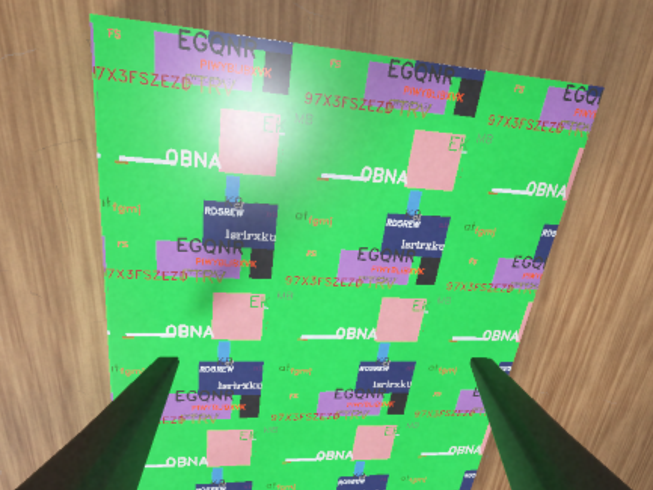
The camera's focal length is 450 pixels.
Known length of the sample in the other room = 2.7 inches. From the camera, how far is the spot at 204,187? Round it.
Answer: approx. 6 inches
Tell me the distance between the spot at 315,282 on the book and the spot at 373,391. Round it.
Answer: approx. 2 inches
